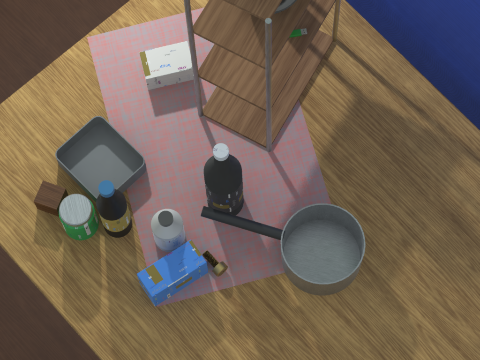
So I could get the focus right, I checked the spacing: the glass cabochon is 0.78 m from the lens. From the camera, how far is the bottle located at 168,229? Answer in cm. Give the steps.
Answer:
Physical size ≈ 6.3 cm
Opposite edges: (153, 234), (183, 226)
Apparent size = √((183 − 153)² + (234 − 226)²) = 31 px
Focal length ≈ 1440 px
Depth = focal length × physical size / apparent size = 1440 × 6.3 / 31 = 292.6 cm
